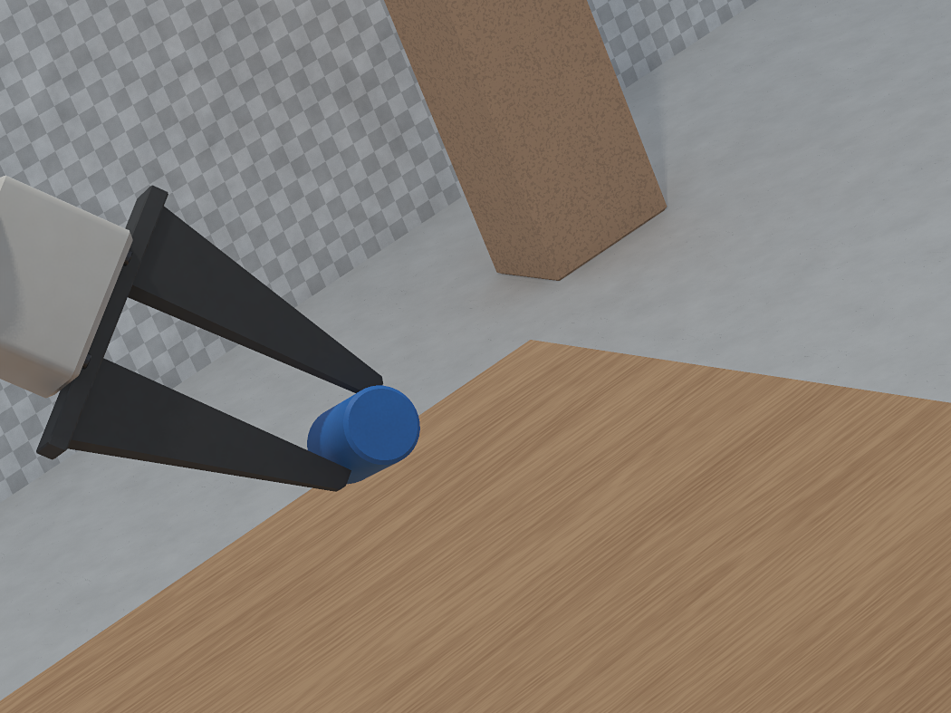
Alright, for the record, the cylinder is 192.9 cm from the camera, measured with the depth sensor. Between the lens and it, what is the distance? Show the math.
Depth ~ 192.9 cm (your figure)
Answer: 192.9 cm
